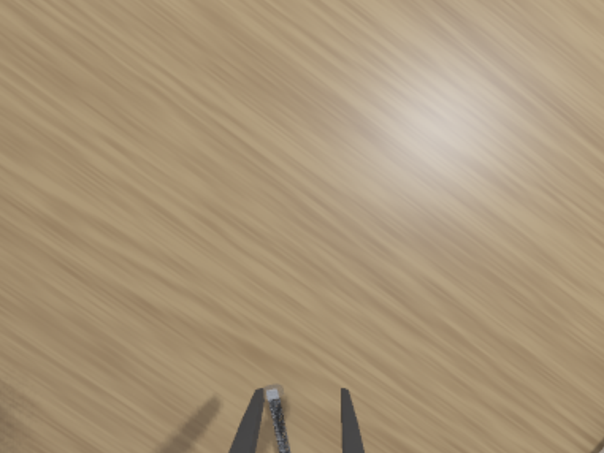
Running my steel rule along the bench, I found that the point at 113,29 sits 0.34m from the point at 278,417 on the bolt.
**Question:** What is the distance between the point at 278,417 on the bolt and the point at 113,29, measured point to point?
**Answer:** 0.34m

